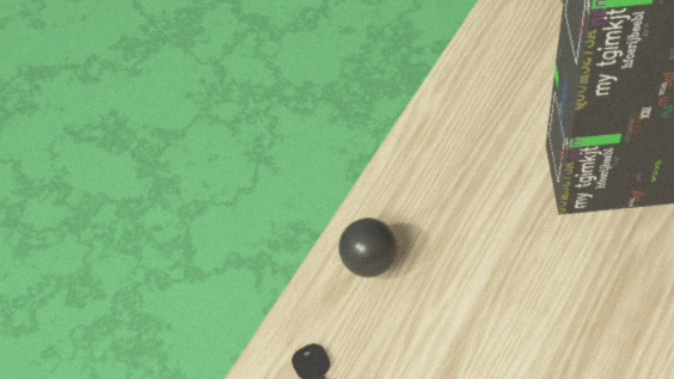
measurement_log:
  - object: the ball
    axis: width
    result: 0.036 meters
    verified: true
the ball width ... 0.036 meters
